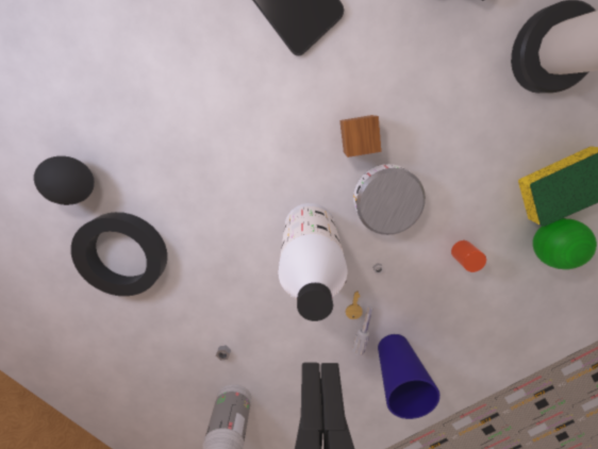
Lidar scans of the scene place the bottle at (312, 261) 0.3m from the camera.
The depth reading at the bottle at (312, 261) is 0.3m.
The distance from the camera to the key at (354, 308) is 0.49m.
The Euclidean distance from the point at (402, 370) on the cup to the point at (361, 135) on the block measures 0.31m.
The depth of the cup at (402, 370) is 0.43m.
